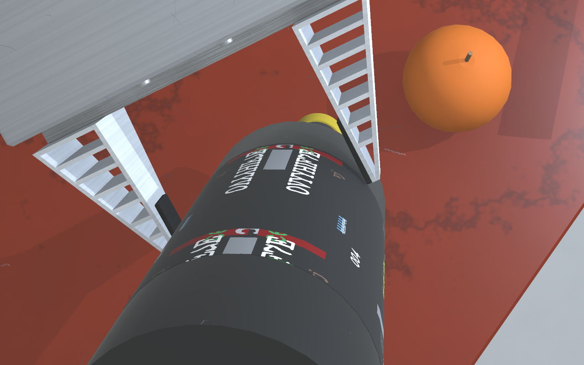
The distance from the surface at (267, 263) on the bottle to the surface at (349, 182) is 97mm.
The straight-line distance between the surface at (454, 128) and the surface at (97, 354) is 355mm.
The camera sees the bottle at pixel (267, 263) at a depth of 219mm.
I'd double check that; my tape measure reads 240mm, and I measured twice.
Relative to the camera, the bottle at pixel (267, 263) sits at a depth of 240mm.
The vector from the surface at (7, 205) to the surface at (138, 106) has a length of 112mm.
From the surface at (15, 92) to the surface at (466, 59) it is 298mm.
